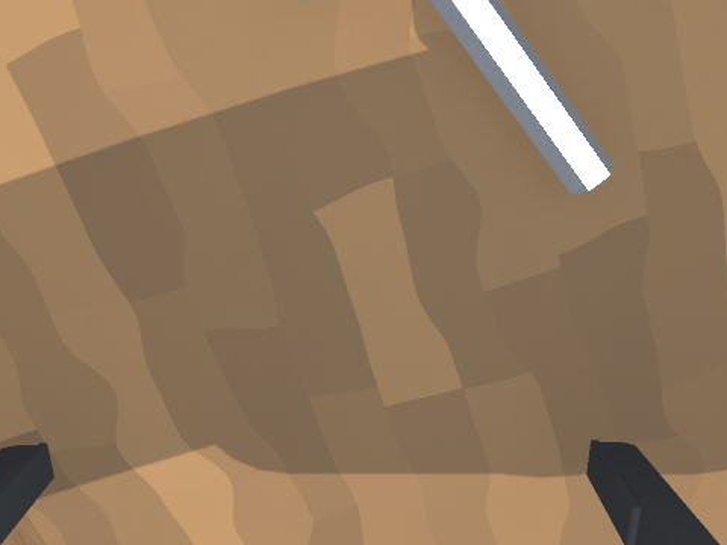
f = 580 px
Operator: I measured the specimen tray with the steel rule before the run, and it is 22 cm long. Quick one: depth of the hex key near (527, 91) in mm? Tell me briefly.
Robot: Maybe 85 mm.
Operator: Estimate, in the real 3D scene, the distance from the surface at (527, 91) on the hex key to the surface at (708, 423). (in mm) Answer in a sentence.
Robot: It comes to 73 mm.
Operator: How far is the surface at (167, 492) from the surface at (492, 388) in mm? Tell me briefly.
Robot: Just about 68 mm.
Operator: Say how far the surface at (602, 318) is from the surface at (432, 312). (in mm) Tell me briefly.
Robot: 30 mm or so.
